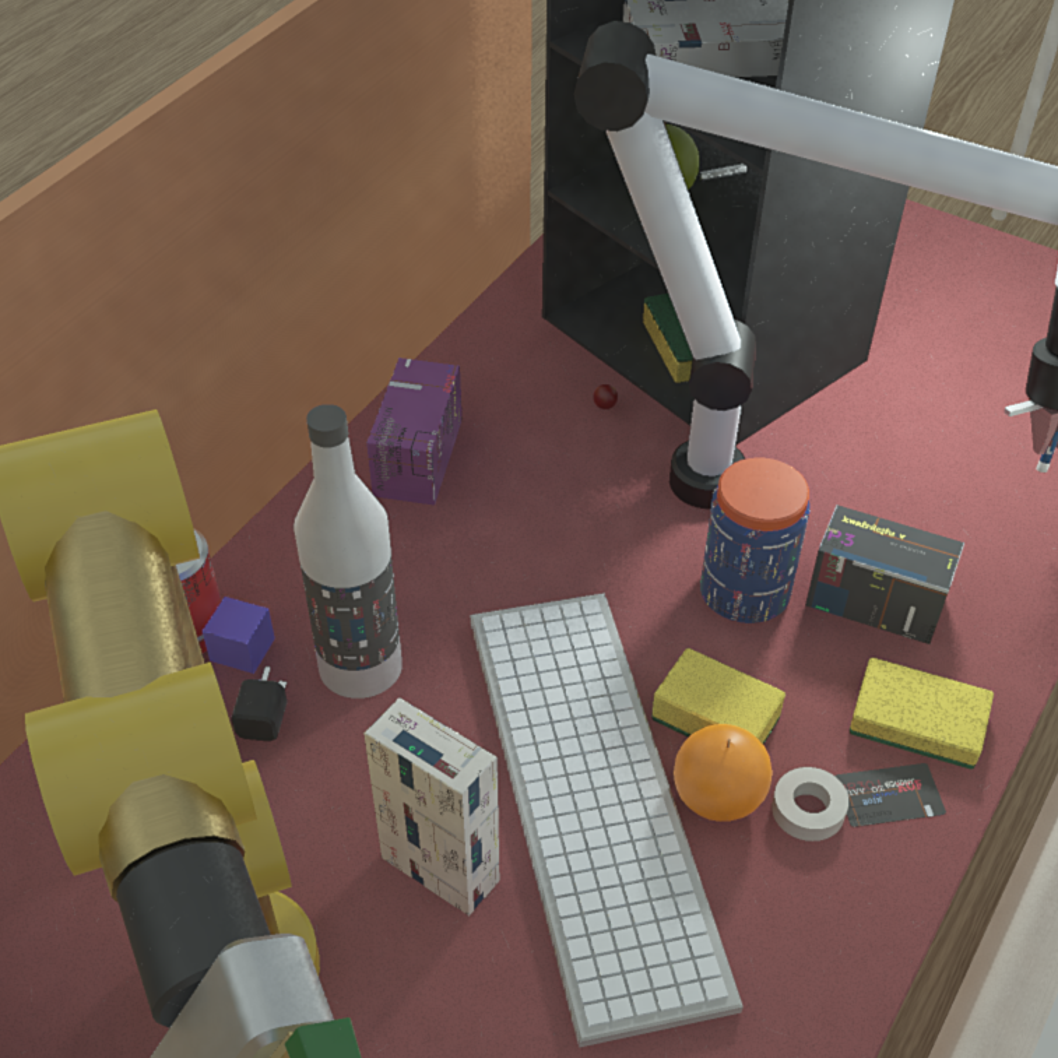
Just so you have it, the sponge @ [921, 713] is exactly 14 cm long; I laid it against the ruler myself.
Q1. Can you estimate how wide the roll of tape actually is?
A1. about 7.8 cm

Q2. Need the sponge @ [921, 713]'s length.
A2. 14 cm

